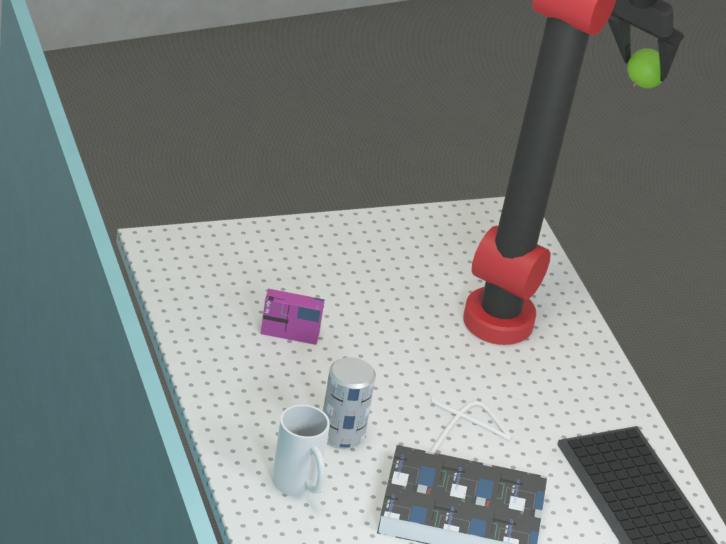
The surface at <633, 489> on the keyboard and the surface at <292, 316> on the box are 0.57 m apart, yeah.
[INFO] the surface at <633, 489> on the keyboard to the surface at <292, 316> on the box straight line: 0.57 m
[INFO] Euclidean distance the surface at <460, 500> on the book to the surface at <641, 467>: 0.3 m
